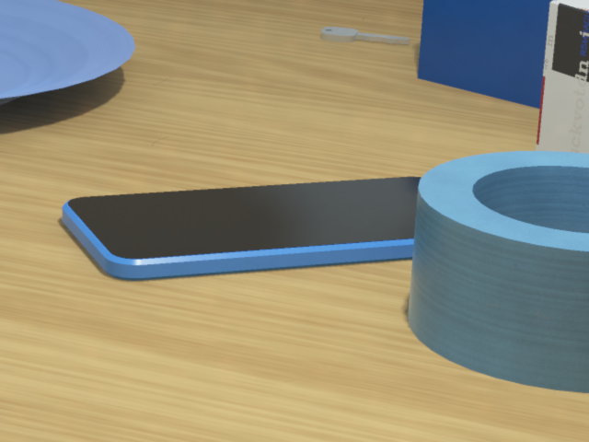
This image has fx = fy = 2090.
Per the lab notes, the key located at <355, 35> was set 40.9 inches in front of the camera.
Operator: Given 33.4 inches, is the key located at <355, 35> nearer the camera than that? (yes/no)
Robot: no
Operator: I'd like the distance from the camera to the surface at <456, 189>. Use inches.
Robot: The distance from the camera to the surface at <456, 189> is 26.1 inches.
